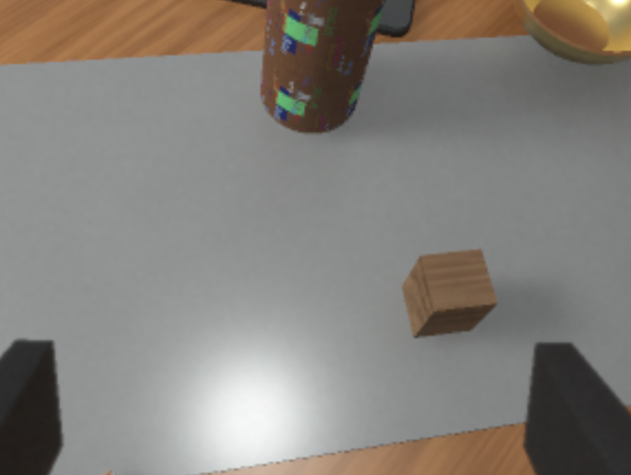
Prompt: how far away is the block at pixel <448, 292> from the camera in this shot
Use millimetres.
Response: It's roughly 303 mm from the lens.

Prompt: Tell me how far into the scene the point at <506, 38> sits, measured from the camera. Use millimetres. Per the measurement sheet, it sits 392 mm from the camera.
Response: That's 392 mm.

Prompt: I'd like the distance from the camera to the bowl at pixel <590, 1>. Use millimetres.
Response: It's 405 mm away.

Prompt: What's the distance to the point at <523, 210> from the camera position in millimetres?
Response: 346 mm from the camera.

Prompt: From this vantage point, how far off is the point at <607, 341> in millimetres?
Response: 324 mm.

